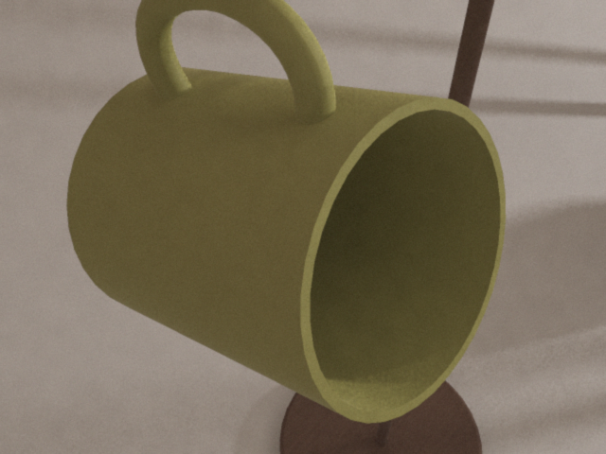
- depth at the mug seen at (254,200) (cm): 18.1
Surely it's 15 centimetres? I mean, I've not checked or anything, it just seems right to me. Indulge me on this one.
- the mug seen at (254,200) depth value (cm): 18.1
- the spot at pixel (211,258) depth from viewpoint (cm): 19
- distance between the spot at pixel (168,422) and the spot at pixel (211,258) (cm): 46
